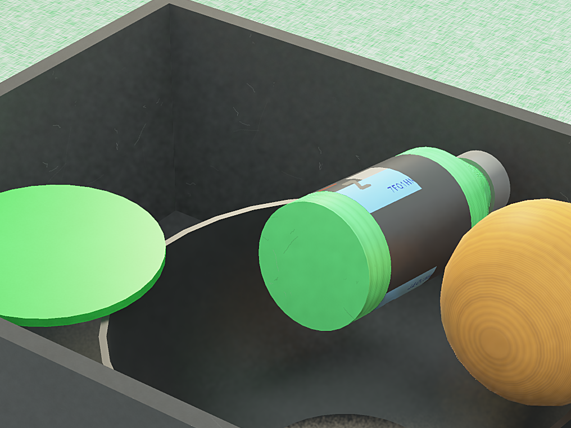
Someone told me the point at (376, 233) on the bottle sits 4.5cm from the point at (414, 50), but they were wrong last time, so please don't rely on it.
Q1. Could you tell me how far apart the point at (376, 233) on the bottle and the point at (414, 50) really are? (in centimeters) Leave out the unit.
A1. 212.3

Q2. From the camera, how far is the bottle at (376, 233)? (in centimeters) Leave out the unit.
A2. 72.8

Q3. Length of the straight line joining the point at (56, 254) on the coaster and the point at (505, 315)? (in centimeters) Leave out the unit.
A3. 20.6

